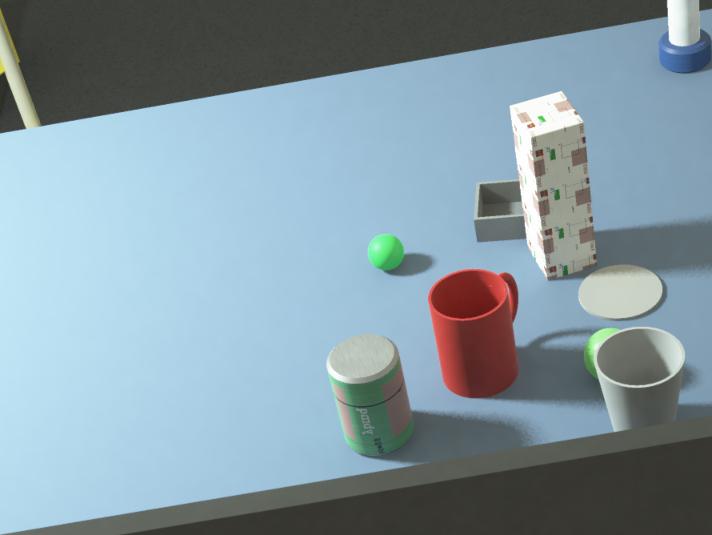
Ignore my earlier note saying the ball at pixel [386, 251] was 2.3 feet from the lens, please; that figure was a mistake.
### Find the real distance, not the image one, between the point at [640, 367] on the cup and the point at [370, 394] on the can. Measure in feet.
0.9 feet

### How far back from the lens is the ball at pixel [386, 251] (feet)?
5.8 feet

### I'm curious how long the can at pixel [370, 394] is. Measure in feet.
0.4 feet

